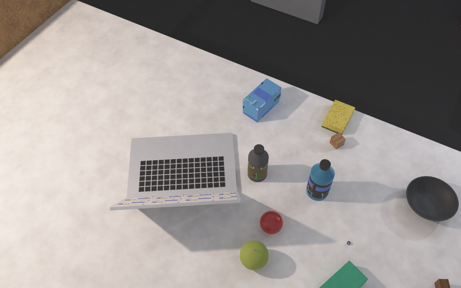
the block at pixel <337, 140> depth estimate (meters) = 1.44
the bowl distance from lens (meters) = 1.35
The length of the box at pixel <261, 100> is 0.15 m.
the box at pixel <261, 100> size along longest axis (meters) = 0.15
